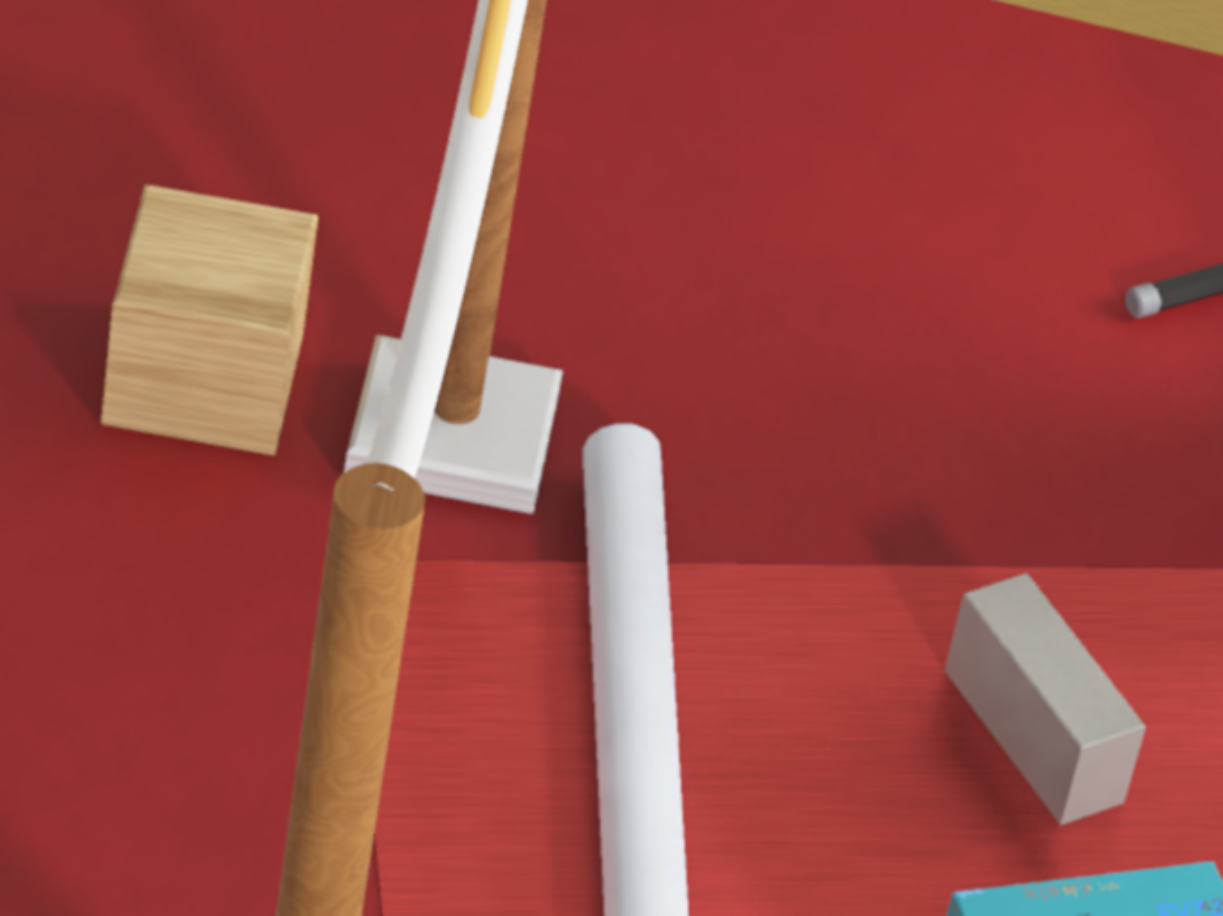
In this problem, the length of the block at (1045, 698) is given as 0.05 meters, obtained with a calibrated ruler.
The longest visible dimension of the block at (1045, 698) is 0.05 meters.
